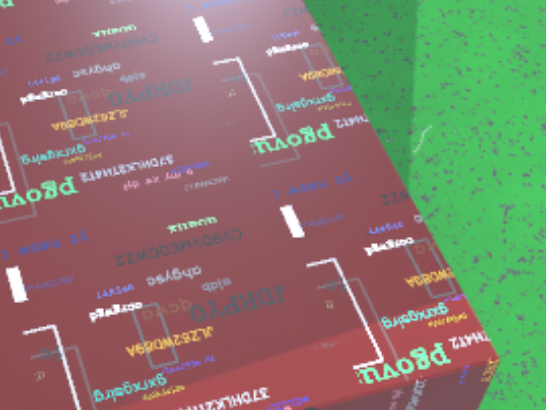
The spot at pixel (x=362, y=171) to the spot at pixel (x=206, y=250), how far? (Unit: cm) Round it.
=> 6 centimetres
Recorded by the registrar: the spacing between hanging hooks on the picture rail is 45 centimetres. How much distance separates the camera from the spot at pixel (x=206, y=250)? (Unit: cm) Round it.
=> 36 centimetres
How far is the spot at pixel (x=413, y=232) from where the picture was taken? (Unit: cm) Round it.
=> 37 centimetres
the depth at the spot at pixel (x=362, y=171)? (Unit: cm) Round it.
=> 38 centimetres
